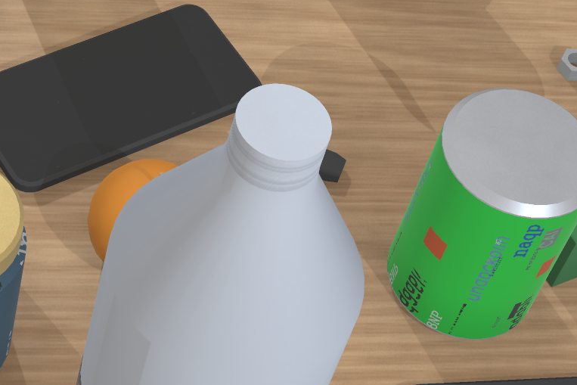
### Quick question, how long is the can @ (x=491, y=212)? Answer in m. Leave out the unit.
0.126

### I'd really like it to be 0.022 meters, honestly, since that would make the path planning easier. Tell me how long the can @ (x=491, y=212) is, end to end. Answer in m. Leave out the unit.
0.126

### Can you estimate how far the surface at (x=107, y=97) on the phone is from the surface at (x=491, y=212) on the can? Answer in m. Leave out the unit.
0.224

